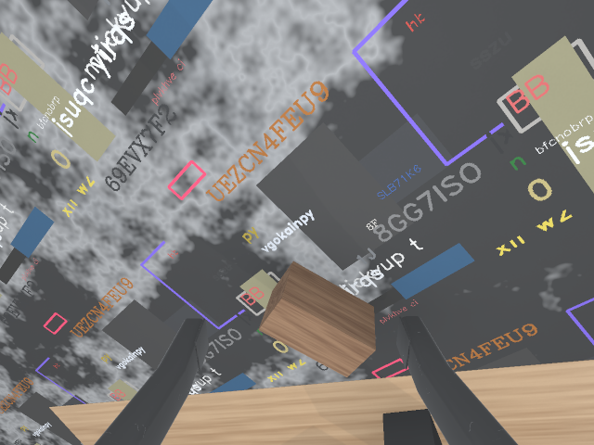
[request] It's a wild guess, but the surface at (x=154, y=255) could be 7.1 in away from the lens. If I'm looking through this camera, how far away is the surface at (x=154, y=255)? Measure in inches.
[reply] 7.5
